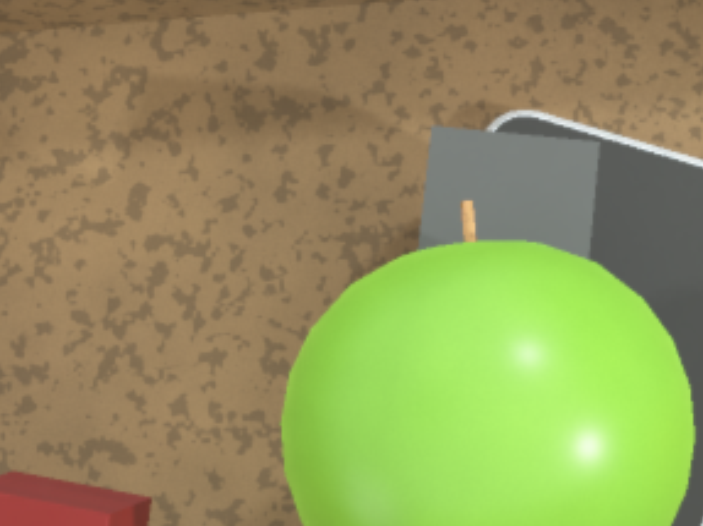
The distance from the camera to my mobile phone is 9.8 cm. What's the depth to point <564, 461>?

63.1 cm

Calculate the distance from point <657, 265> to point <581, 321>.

10.2 cm

